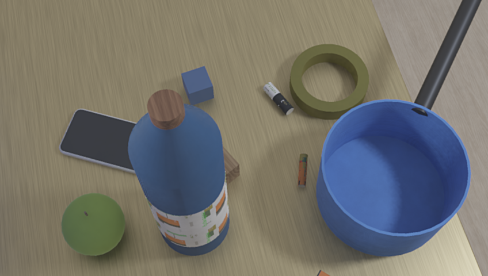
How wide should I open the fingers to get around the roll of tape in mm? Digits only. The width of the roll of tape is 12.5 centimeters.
125

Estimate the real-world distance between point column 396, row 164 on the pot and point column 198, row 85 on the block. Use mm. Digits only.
337

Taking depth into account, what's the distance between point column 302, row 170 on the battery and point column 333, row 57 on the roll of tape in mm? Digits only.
210

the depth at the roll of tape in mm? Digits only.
1088

